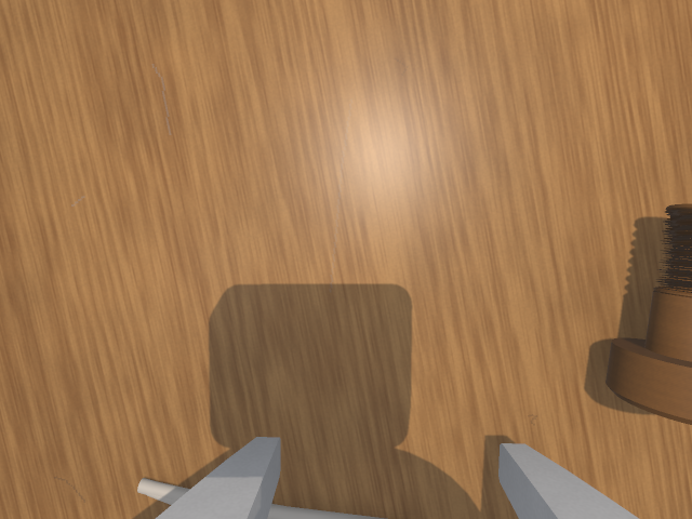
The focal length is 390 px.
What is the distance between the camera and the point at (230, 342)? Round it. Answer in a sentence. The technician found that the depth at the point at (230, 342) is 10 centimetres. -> No need to estimate: it's 10 centimetres.
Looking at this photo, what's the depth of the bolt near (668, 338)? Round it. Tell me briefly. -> 8 centimetres.
